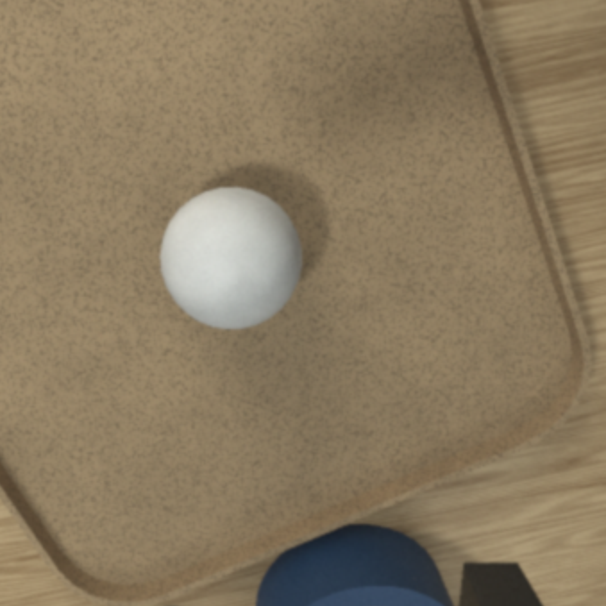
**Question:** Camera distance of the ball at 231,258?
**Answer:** 11.7 in

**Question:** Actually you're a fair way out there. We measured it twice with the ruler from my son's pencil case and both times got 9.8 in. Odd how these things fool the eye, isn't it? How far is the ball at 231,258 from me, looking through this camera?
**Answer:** 9.8 in

